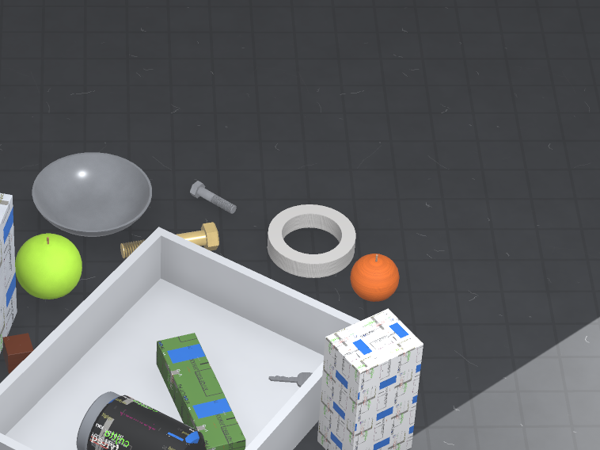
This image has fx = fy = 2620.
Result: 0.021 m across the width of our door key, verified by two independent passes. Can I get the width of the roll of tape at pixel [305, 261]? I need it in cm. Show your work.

Distance from the camera ≈ 328.2 cm
Opposite edges: (267, 241), (355, 241)
Size in pixels = 355 − 267 = 88 px
Physical size = distance from the camera × size in pixels / focal length = 328.2 × 88 / 2620 = 11.0 cm
